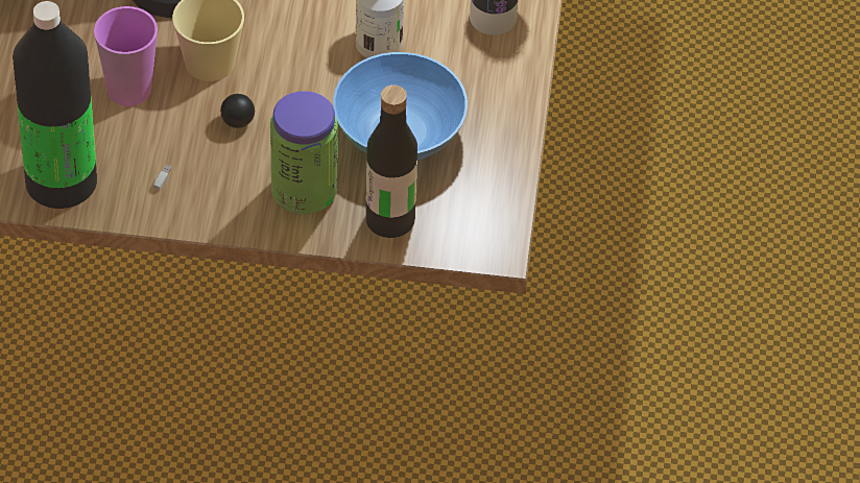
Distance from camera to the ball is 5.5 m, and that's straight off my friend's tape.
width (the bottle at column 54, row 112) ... 0.1 m
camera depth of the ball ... 5.5 m
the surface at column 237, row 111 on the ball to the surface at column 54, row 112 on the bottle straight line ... 0.4 m
